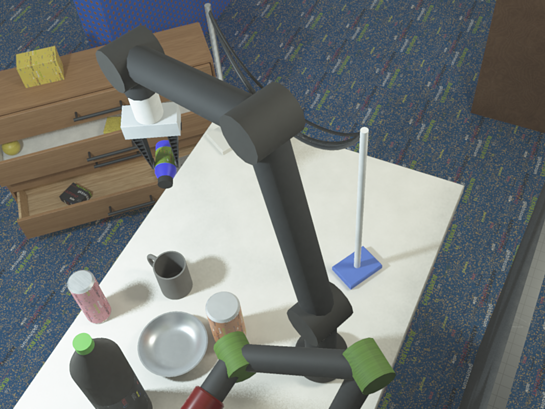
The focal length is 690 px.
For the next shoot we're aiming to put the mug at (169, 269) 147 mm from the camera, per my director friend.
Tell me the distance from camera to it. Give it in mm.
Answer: 1469
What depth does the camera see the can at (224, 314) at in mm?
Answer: 1283
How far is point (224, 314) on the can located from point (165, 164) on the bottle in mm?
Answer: 319
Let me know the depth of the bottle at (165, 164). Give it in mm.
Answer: 1369
